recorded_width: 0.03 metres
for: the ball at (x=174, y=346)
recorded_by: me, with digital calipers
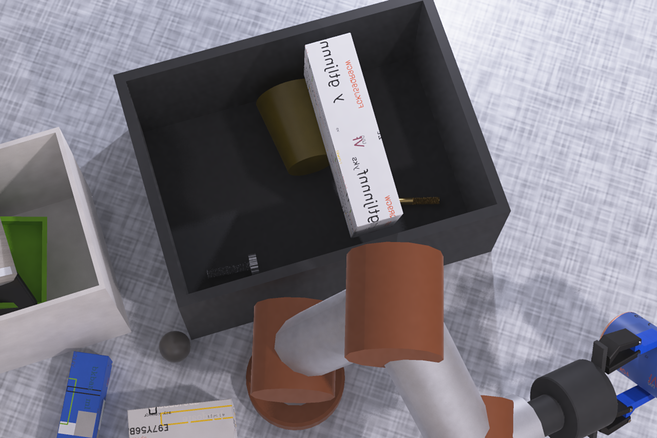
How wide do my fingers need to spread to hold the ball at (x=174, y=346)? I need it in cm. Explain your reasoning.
Actual span ≈ 3.0 cm, as given
Answer: 3.0 cm
